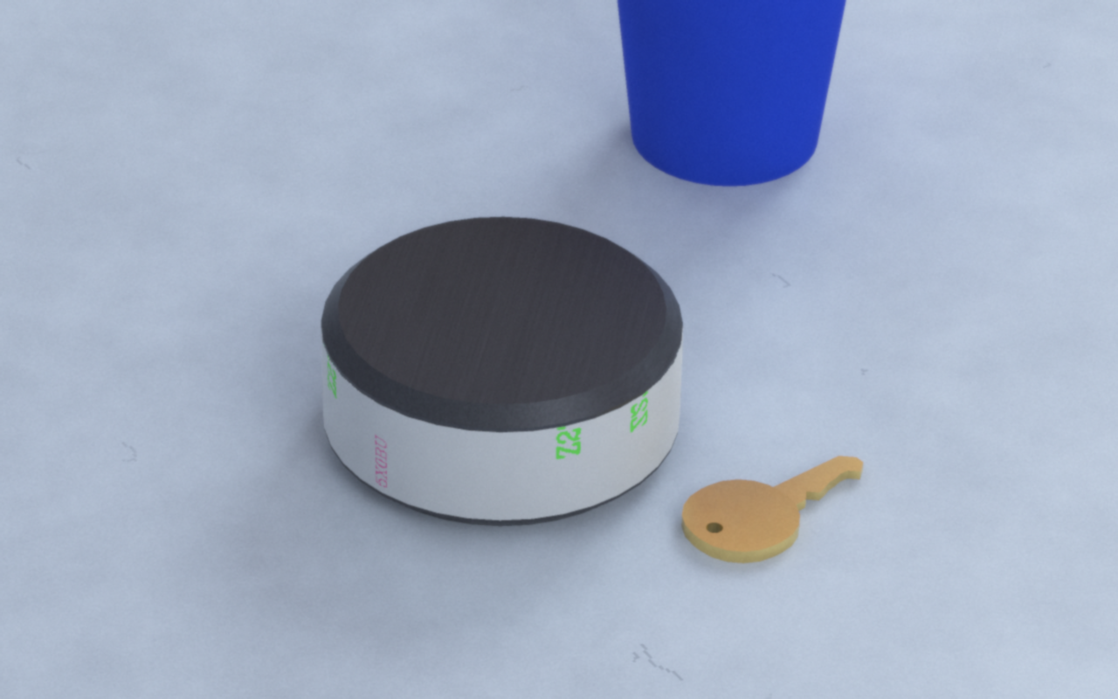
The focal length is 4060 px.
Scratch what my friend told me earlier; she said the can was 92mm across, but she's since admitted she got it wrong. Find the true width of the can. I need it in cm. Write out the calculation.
Distance from the camera ≈ 94.5 cm
Endpoints: (322, 371), (680, 371)
Size in the image = 680 − 322 = 358 px
Physical size = distance from the camera × size in the image / focal length = 94.5 × 358 / 4060 = 8.3 cm
